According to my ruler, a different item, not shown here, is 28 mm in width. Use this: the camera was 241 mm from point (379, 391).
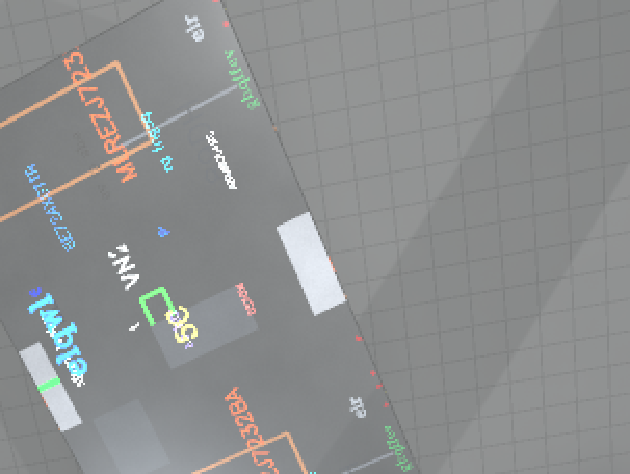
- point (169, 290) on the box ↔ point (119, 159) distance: 55 mm
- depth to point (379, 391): 241 mm
